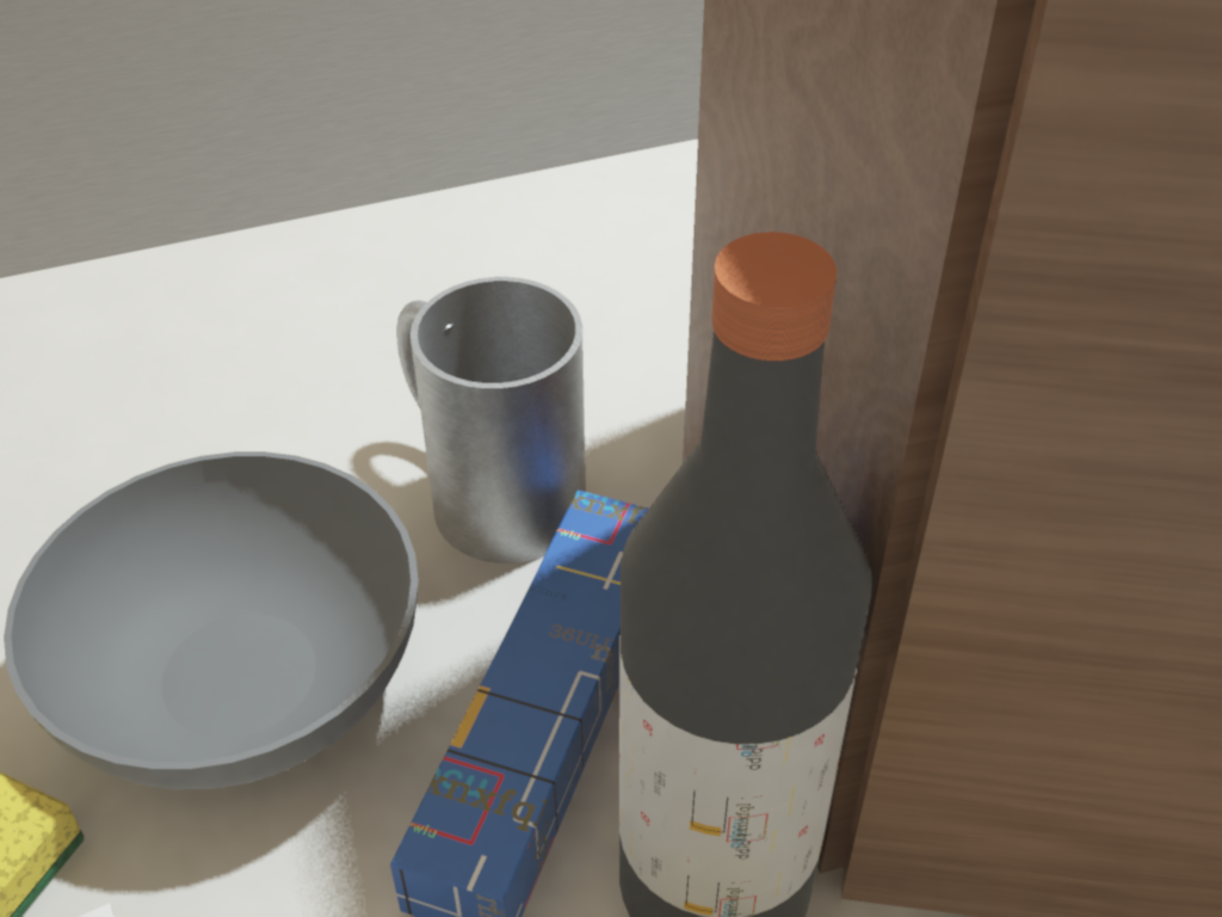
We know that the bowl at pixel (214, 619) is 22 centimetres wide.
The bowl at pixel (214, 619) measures 22 centimetres across.
